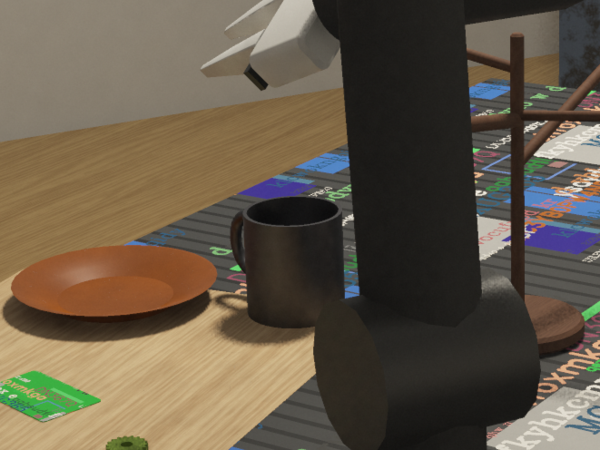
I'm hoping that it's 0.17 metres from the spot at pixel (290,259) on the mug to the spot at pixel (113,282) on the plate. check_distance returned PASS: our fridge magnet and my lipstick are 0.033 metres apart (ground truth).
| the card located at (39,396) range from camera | 1.531 metres |
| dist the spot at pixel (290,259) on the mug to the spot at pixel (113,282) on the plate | 0.197 metres |
